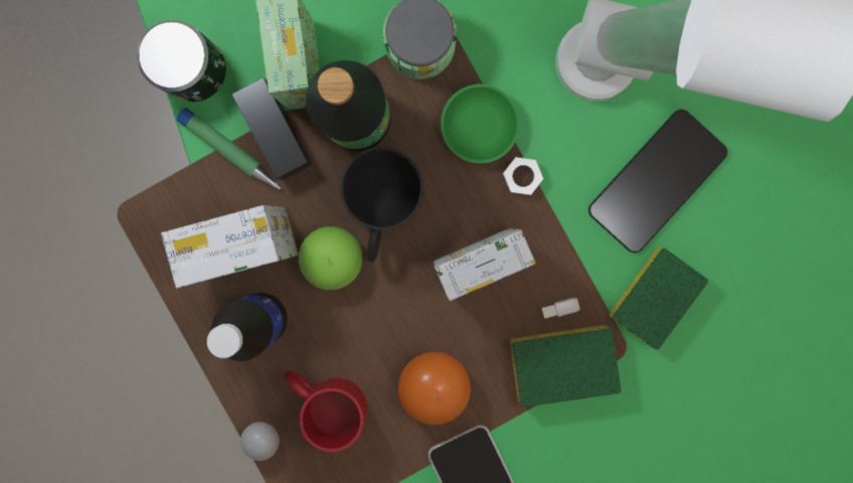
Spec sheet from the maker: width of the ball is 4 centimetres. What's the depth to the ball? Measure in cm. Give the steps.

Physical span = 4.0 cm (given)
Endpoints: (246, 428), (273, 454)
Span in pixels = √((273 − 246)² + (454 − 428)²) = 37 px
Focal length ≈ 1100 px
Depth = focal length × physical span ÷ span in pixels = 1100 × 4.0 ÷ 37 = 118.9 cm
